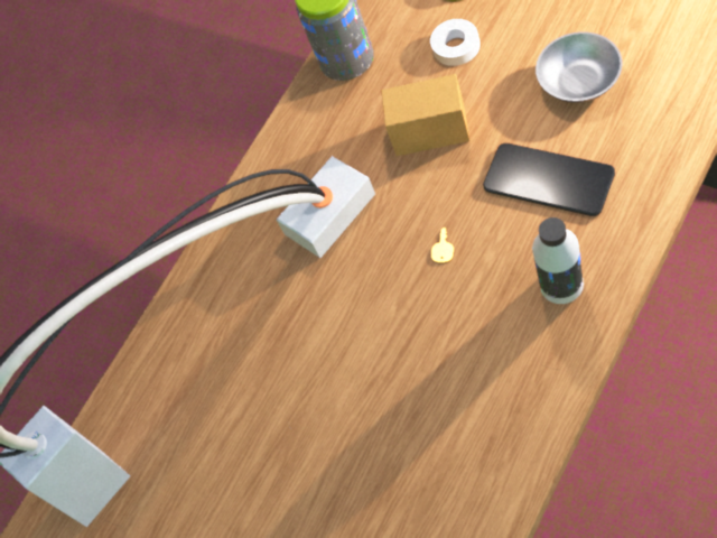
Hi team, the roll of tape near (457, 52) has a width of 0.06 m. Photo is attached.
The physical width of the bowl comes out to 0.1 m.
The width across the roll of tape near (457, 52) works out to 0.06 m.
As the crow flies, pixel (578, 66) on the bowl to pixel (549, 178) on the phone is 0.17 m.
